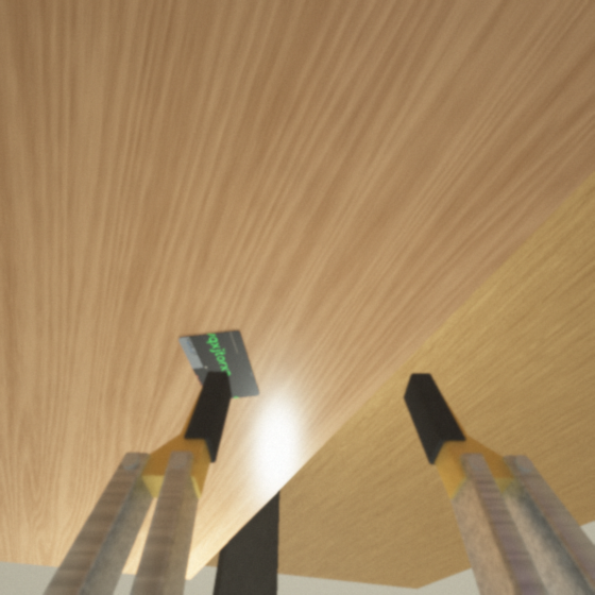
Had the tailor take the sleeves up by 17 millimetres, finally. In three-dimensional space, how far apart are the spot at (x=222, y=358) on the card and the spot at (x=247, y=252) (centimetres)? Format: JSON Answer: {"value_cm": 10.8}
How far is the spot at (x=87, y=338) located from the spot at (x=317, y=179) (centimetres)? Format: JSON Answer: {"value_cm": 22.7}
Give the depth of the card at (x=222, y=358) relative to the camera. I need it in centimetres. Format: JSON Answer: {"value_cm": 24.9}
